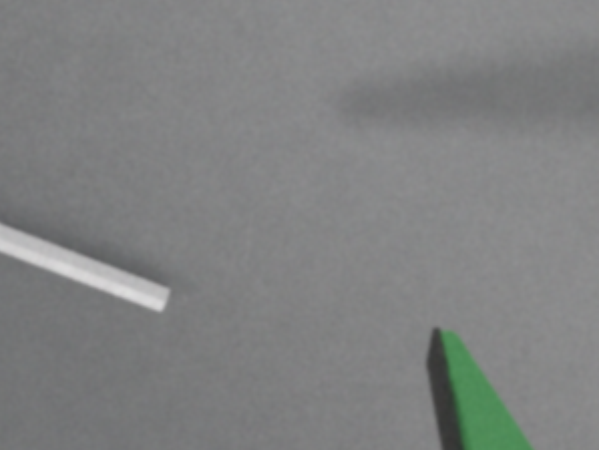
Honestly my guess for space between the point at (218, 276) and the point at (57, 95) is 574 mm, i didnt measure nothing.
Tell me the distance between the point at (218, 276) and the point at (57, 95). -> 53 mm
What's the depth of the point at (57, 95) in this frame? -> 171 mm
